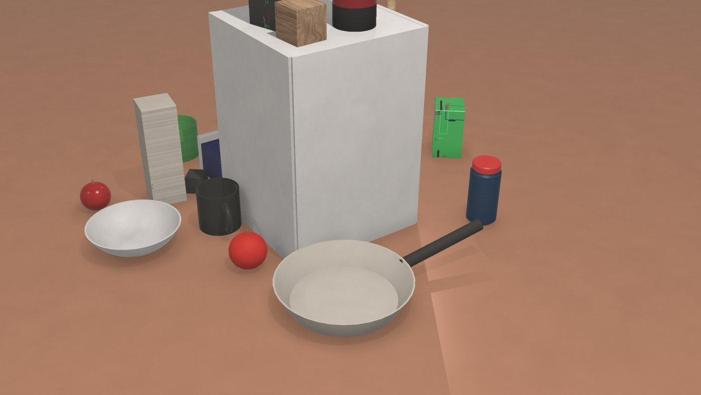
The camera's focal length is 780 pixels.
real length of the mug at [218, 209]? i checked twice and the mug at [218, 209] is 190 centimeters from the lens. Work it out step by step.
Distance from the camera ≈ 190.0 cm (given)
Edge pixels: (216, 178), (222, 235)
Size in the image = √((222 − 216)² + (235 − 178)²) = 57 px
True size = distance from the camera × size in the image ÷ focal length = 190.0 × 57 ÷ 780 = 13.9 cm
